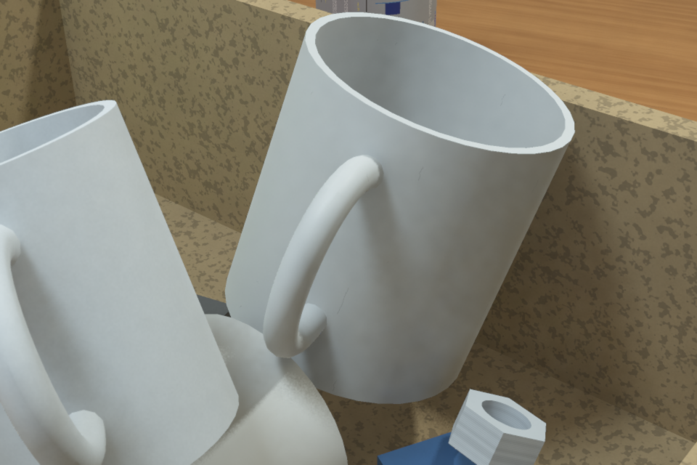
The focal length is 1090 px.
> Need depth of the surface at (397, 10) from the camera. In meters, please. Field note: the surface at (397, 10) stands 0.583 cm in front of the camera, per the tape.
Roughly 0.583 m. The 0.583 cm figure must have the wrong number or unit.
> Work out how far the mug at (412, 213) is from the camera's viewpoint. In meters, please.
About 0.31 m
